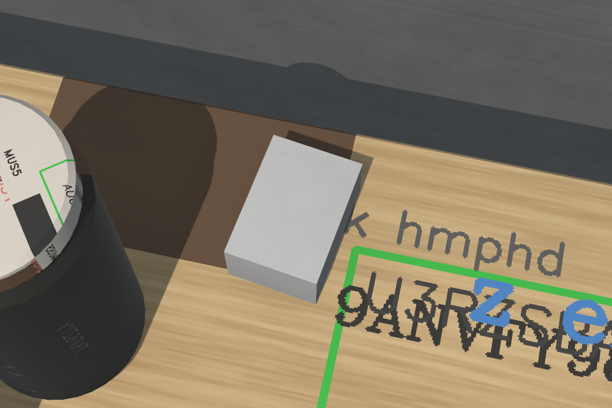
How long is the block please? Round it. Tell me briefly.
Around 6 centimetres long.
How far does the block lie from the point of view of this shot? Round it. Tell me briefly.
45 centimetres or so.
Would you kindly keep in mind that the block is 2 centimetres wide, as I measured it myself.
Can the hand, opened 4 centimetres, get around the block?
yes
